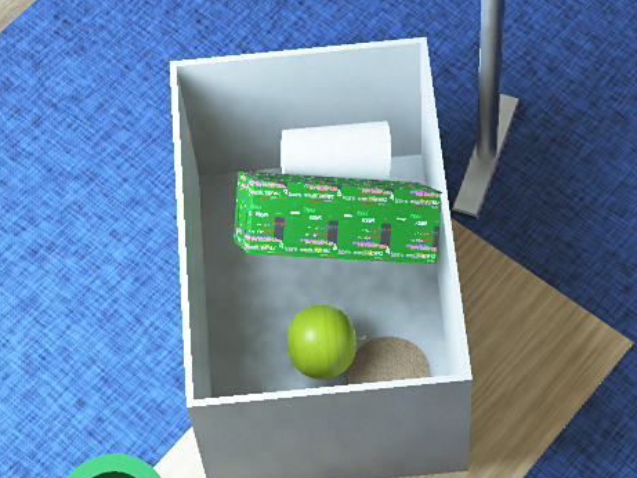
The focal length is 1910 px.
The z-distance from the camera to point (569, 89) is 2.15 metres.
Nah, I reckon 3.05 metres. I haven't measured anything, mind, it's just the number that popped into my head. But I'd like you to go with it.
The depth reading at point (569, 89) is 2.15 metres.
